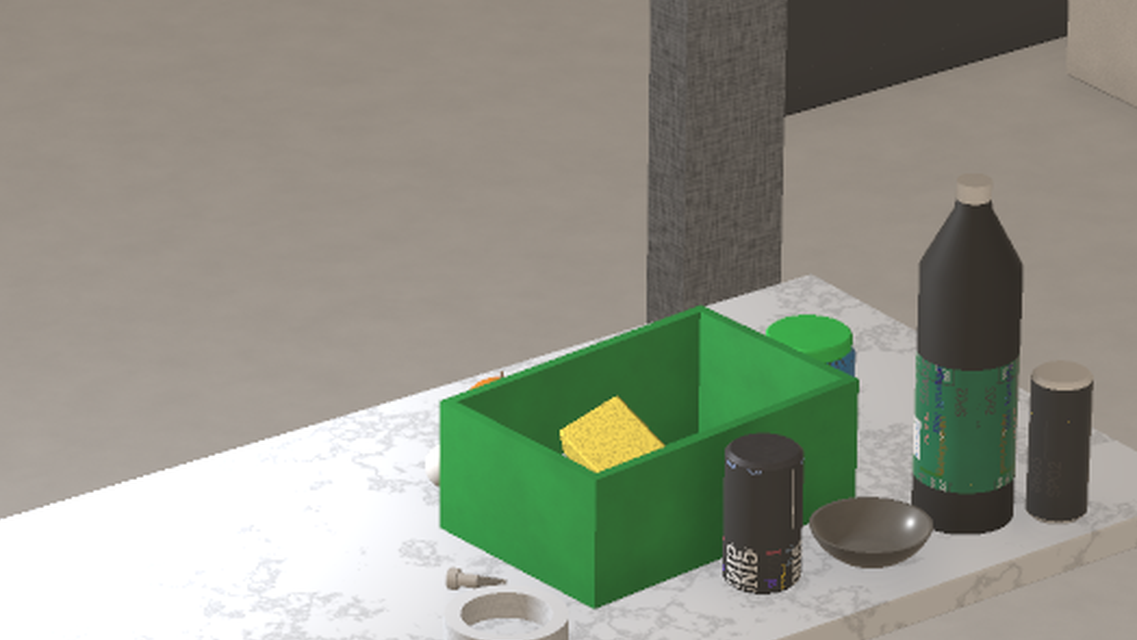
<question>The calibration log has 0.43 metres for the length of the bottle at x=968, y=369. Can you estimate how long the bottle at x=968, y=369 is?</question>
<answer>0.43 metres</answer>
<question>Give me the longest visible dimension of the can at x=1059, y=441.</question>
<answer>approx. 0.19 metres</answer>
